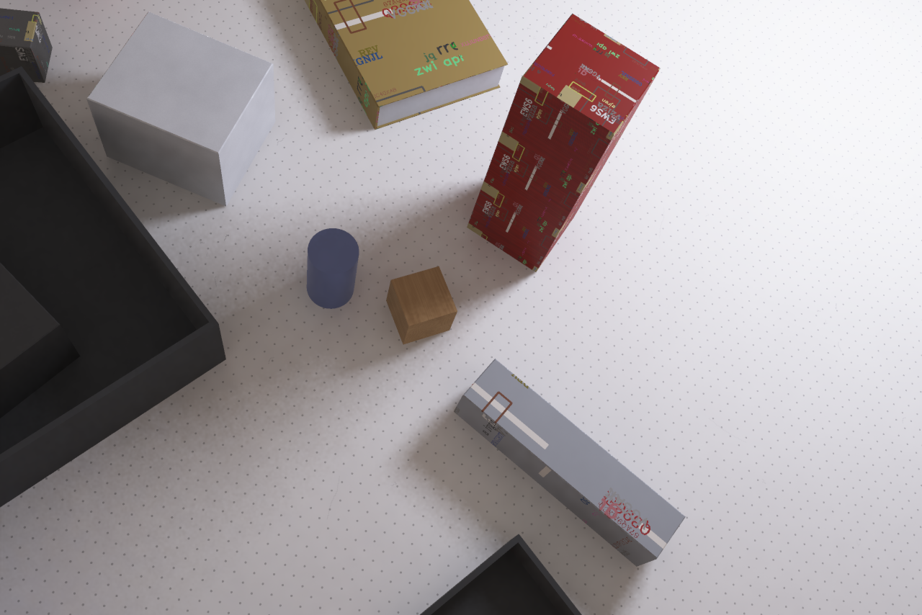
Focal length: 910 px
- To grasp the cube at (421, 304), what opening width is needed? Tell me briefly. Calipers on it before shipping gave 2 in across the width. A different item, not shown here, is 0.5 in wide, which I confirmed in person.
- 2 in, going by the figure you gave.
